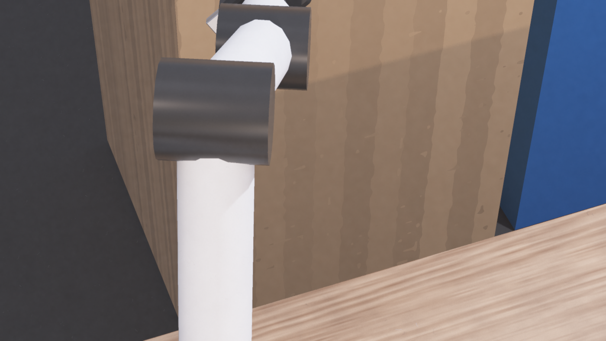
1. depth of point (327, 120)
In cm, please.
202.6 cm
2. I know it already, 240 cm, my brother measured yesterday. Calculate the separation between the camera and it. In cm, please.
240 cm
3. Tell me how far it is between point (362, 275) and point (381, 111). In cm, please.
43.3 cm
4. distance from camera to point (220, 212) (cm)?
120.7 cm
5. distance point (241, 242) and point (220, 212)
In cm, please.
4 cm
